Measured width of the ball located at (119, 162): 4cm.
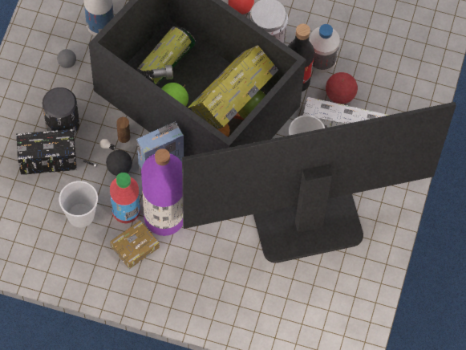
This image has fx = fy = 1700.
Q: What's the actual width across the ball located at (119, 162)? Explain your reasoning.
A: True size = 4.0 cm (your figure)
No estimate is needed, so the answer is 4.0 cm.
